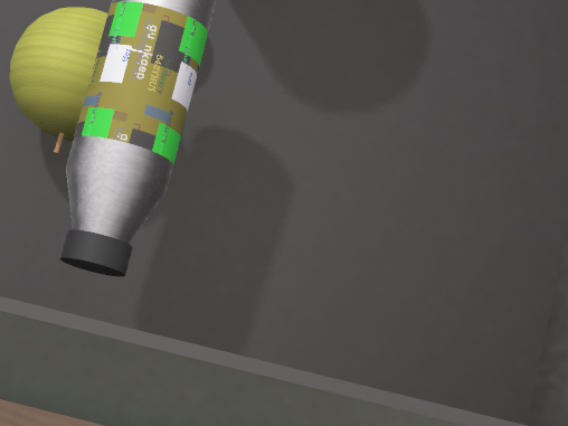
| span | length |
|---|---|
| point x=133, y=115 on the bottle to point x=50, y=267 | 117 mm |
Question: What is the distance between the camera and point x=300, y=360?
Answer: 815 mm from the camera.

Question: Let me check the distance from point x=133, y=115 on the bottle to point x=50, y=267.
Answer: It's 117 mm, as stated.

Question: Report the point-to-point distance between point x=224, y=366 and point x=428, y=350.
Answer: I get 239 mm.

